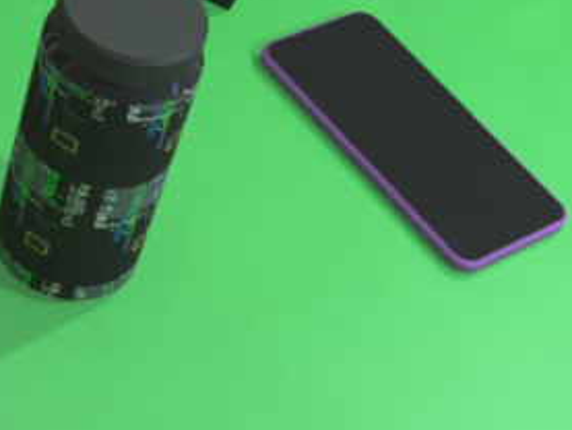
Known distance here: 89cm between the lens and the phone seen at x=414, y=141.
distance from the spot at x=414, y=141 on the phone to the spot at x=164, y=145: 20.7cm
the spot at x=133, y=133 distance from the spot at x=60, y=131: 2.9cm
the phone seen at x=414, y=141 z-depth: 89cm
